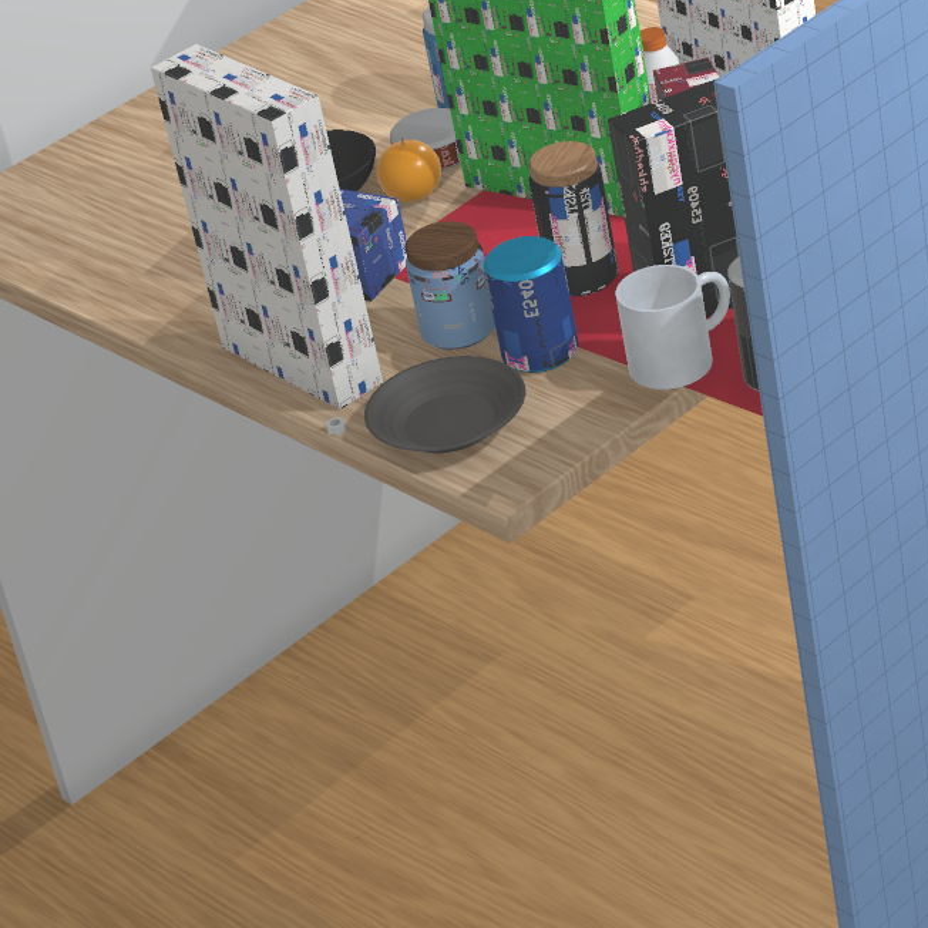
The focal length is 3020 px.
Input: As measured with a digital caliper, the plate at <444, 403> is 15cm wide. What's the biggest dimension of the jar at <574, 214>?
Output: roughly 15cm
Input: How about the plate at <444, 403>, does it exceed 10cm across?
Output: yes
